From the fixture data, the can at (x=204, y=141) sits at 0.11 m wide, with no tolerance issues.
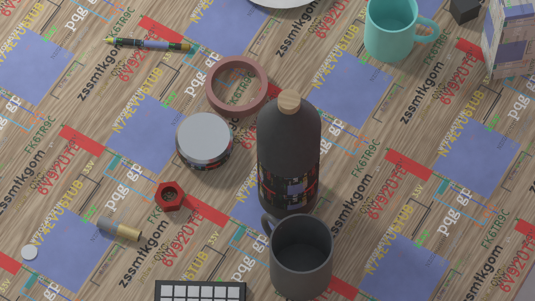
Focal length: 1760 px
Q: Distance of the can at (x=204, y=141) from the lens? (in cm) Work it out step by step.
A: Physical size ≈ 11.0 cm (given)
Endpoints: (175, 142), (232, 139)
Size in pixels = sqrt((232 - 175)^2 + (142 - 139)^2) = 57 px
Depth = focal length * physical size / size in pixels = 1760 * 11.0 / 57 = 339.6 cm
